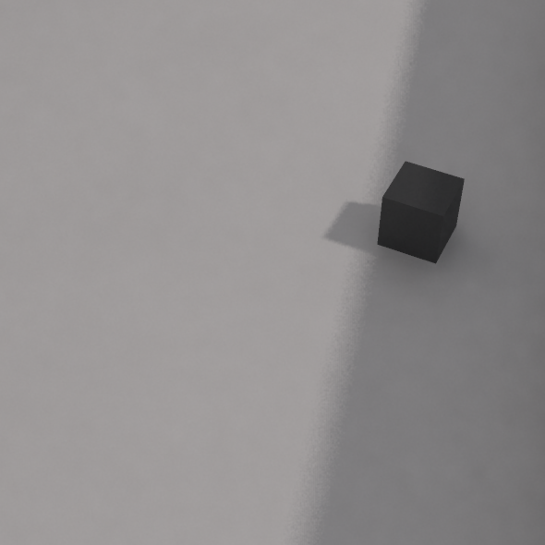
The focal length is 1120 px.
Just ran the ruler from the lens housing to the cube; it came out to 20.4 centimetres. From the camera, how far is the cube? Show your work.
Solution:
Depth = 20.4 cm (as stated)
So the depth is 20.4 cm.
